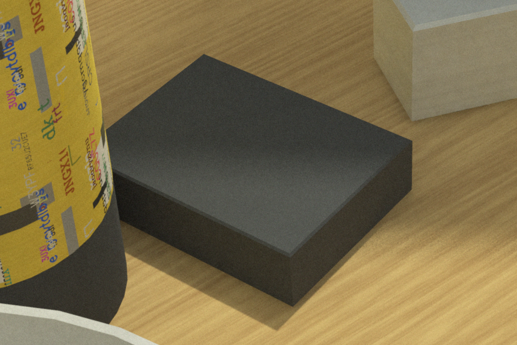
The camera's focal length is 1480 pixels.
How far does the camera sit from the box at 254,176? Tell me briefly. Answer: Around 49.3cm.
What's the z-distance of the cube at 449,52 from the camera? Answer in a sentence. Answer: That's 53.1cm.
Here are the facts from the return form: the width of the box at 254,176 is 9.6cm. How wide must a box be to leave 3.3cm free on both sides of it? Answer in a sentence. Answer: Going by the figure you gave, it's 16.2cm.
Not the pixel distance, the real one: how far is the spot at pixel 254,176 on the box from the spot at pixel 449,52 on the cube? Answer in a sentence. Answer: It comes to 9.1cm.
